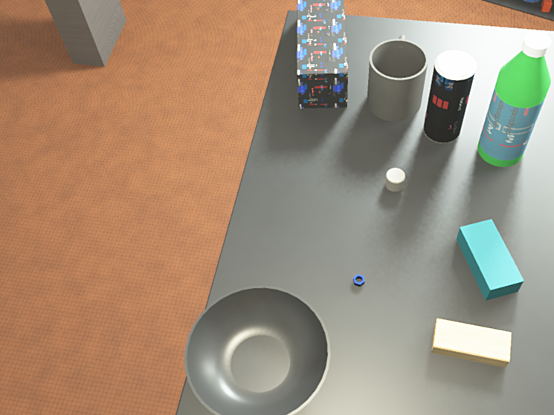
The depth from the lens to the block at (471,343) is 29 inches.
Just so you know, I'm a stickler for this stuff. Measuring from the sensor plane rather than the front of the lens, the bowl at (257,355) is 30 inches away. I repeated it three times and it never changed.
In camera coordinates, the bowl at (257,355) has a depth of 30 inches.
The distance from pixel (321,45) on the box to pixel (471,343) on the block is 19 inches.
